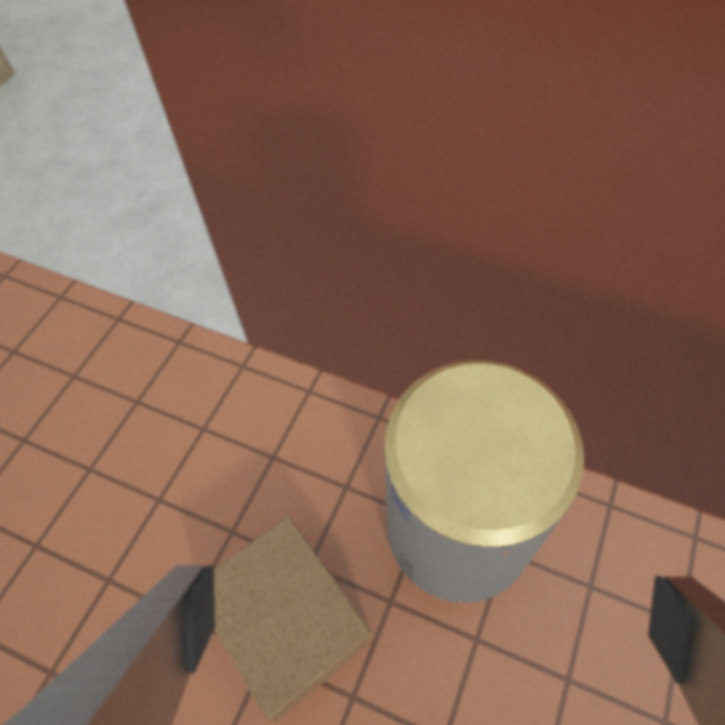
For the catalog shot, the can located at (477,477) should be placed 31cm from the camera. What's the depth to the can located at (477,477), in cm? 23cm
